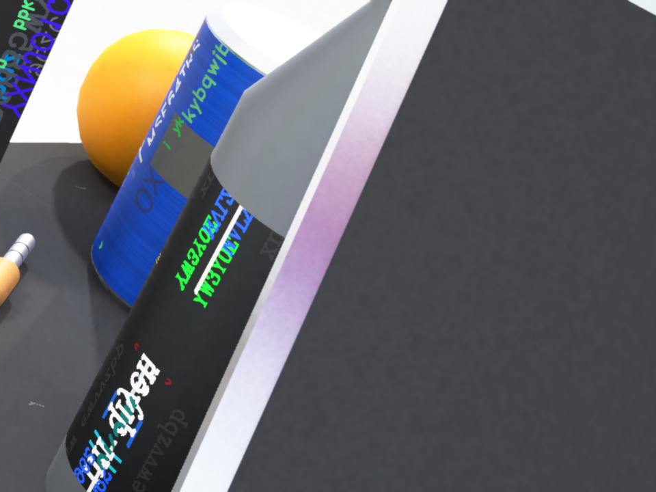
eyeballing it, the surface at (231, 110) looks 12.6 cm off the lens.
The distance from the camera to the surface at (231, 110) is 46.5 cm.
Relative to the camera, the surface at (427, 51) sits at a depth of 28.3 cm.
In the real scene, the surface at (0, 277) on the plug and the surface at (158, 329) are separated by 11.8 cm, point to point.
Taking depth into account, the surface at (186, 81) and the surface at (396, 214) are 21.2 cm apart.
